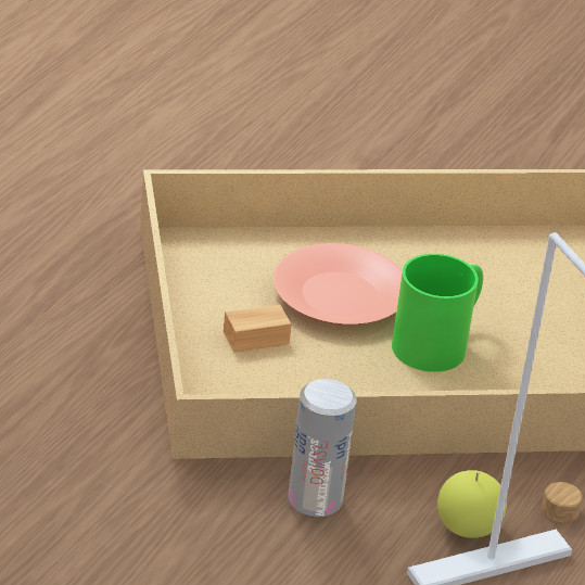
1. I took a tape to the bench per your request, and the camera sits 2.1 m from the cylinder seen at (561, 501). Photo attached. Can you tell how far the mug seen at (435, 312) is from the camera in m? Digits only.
2.23
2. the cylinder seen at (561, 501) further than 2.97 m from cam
No.
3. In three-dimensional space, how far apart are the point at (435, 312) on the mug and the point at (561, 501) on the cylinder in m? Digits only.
0.25
